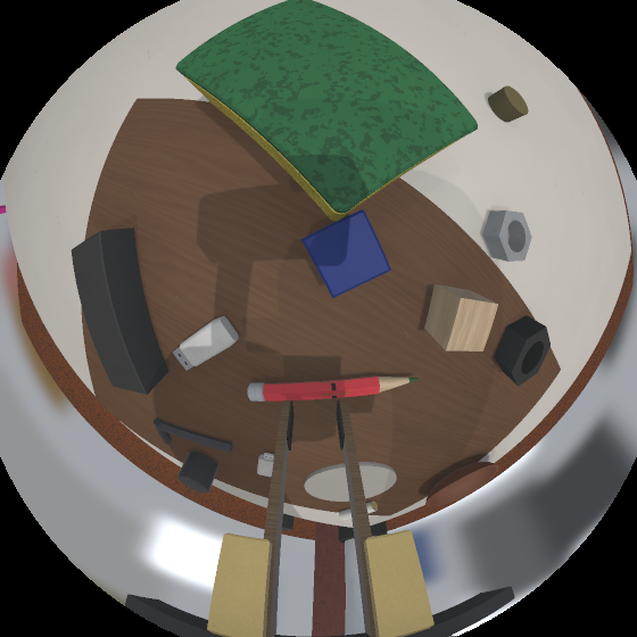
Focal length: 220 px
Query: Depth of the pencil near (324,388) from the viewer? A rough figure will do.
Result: 11 cm
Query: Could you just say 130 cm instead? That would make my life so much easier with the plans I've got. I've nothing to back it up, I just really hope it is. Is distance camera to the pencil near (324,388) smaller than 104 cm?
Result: yes
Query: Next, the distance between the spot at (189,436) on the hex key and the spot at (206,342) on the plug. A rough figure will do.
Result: 10 cm
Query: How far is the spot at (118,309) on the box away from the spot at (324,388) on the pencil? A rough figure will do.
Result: 12 cm
